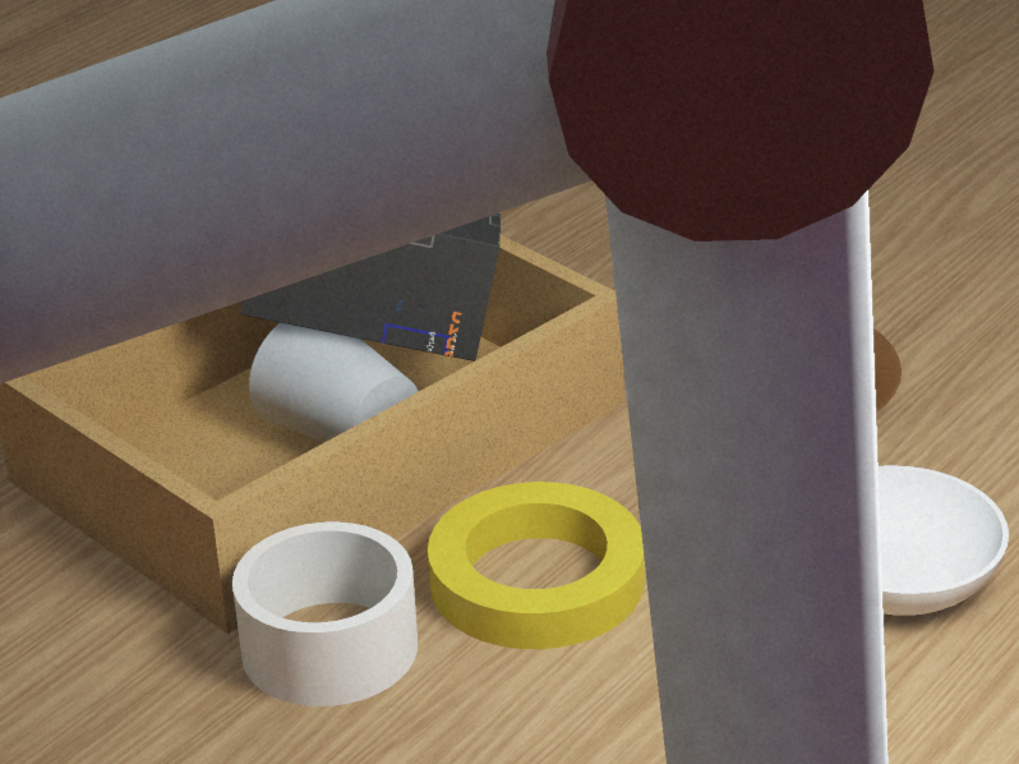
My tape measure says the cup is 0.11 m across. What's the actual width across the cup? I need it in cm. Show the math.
Actual span = 11.0 cm (given)
No estimate is needed, so the answer is 11.0 cm.
